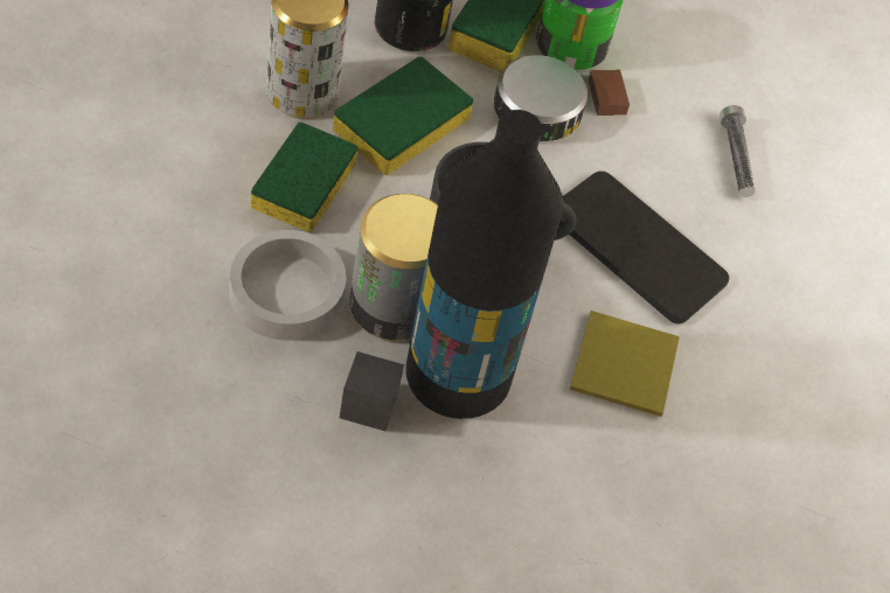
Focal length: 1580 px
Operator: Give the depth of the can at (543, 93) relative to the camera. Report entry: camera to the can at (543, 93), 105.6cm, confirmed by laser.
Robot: It's 105.6cm.
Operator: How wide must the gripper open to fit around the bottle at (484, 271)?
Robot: 6.1cm
